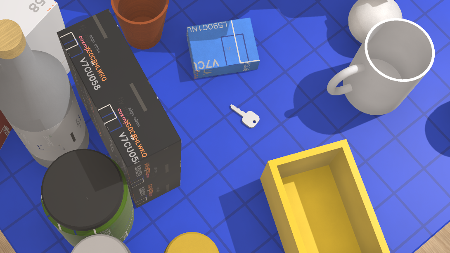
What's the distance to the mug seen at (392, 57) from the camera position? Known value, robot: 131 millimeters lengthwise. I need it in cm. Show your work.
Real size ≈ 13.1 cm (from the question)
Edges: (354, 106), (418, 25)
Apparent size = sqrt((418 - 354)^2 + (106 - 25)^2) = 103 px
Focal length ≈ 720 px
Depth = focal length * real size / apparent size = 720 * 13.1 / 103 = 91.6 cm
